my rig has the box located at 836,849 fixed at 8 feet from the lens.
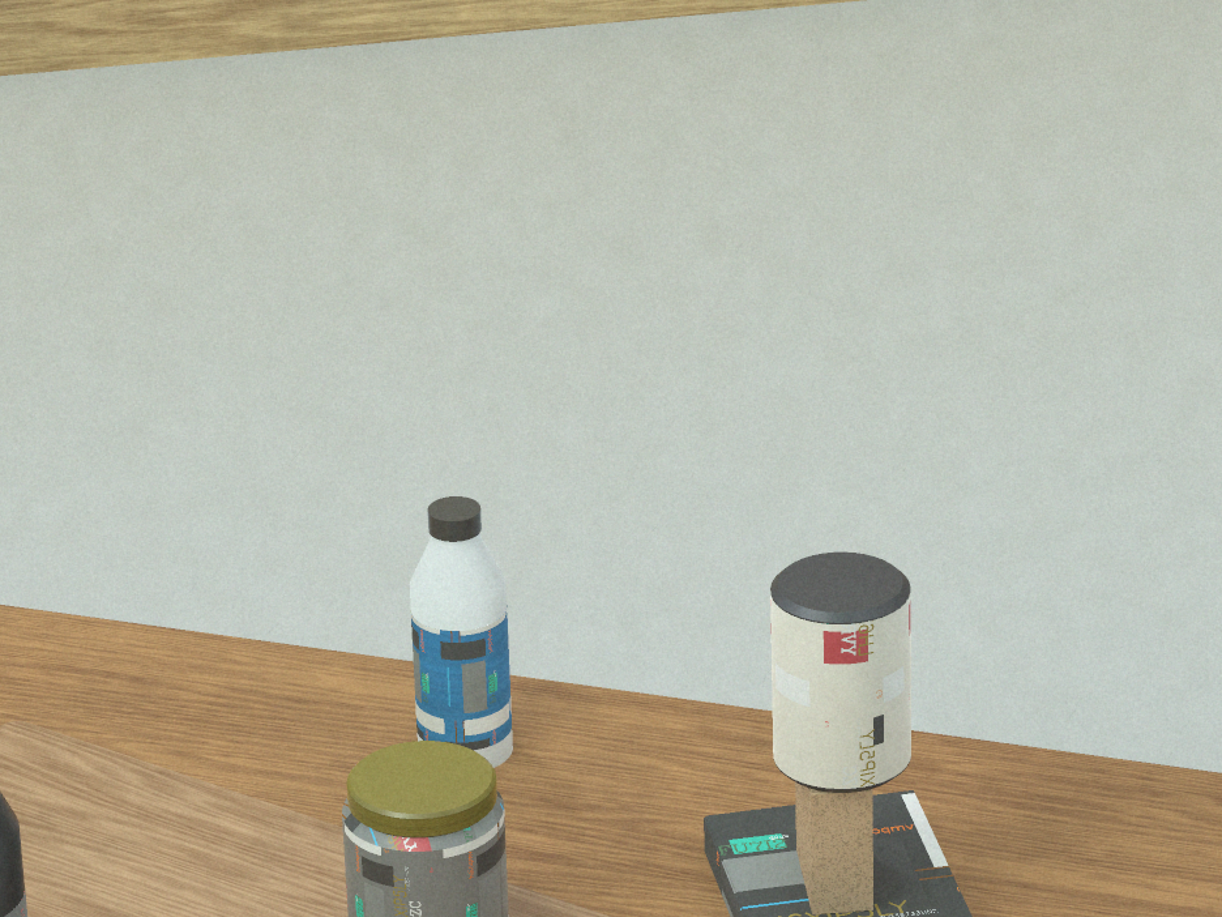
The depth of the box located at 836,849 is 8 feet.
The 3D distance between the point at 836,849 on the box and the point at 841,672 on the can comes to 0.3 feet.
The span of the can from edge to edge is 0.2 feet.
